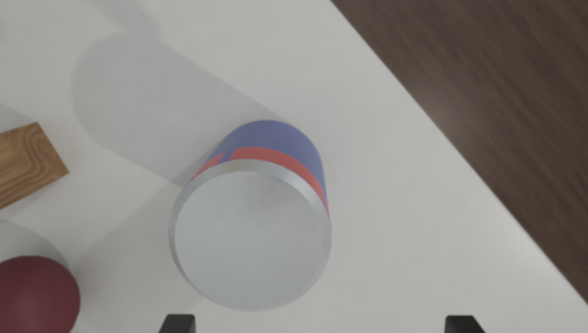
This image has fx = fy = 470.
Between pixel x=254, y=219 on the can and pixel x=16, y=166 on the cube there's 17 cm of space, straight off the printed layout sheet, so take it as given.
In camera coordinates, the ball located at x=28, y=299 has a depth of 29 cm.
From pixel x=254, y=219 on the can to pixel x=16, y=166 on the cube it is 17 cm.
